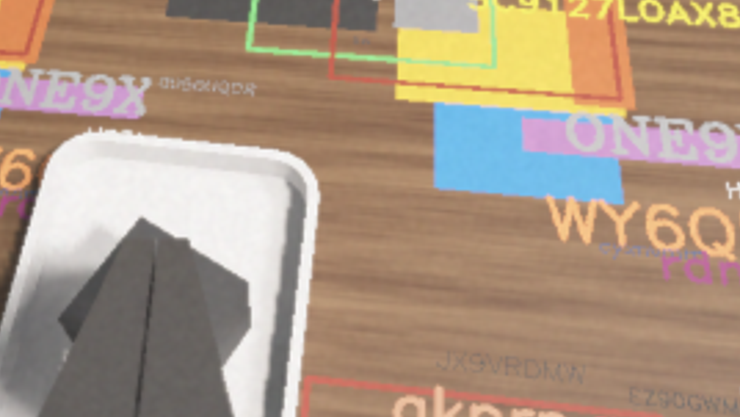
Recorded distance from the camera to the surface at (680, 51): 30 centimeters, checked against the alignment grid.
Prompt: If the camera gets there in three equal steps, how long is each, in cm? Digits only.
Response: 10

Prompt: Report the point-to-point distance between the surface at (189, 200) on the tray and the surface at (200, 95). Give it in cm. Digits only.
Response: 4.2

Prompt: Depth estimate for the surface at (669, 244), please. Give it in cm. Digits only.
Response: 26.5

